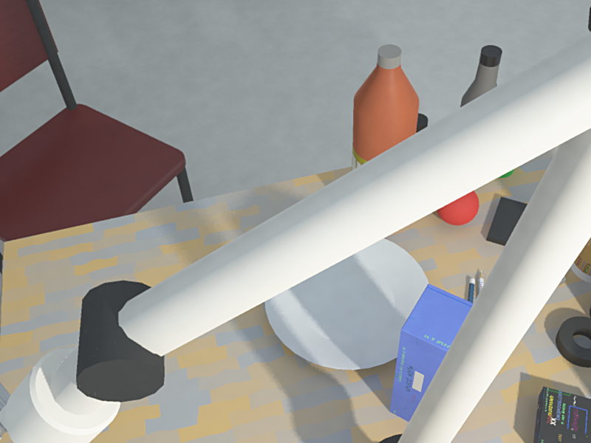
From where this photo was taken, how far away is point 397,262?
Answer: It's about 99.4 cm away.
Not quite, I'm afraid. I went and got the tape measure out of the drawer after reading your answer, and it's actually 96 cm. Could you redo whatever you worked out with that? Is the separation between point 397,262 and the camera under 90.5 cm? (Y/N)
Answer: N
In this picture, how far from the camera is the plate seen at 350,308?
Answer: 92.5 cm.
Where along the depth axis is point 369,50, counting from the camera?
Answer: 260.2 cm from the camera.
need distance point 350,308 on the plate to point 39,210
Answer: I get 90.1 cm.
